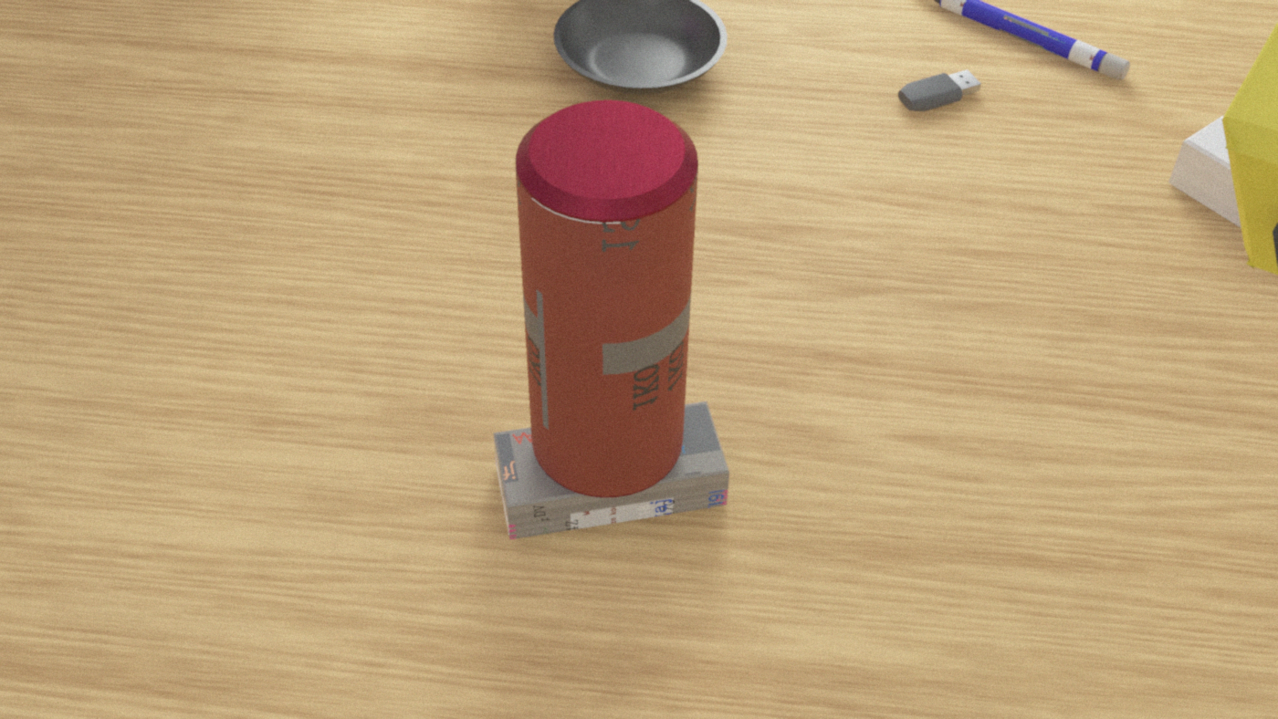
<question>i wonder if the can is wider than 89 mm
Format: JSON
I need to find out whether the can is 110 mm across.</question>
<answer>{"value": false}</answer>
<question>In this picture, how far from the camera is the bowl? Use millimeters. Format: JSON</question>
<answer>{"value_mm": 719}</answer>
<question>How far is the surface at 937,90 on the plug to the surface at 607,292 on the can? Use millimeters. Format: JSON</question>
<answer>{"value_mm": 314}</answer>
